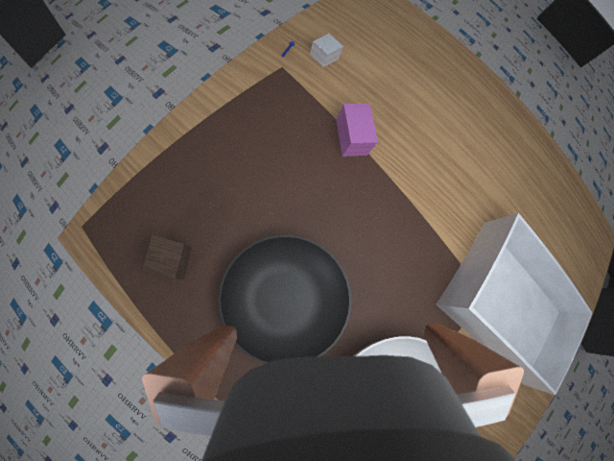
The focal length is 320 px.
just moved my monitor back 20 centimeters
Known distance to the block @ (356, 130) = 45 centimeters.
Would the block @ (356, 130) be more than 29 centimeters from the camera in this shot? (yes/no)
yes
